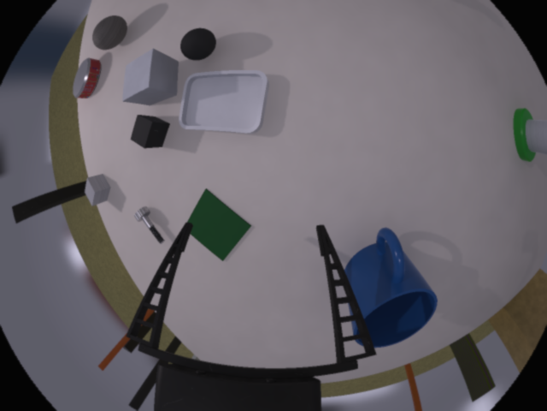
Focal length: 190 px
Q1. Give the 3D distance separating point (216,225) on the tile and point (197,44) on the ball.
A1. 7.9 inches

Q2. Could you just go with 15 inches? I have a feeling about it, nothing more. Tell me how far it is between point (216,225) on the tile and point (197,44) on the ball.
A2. 7.9 inches

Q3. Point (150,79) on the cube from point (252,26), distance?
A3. 4.9 inches

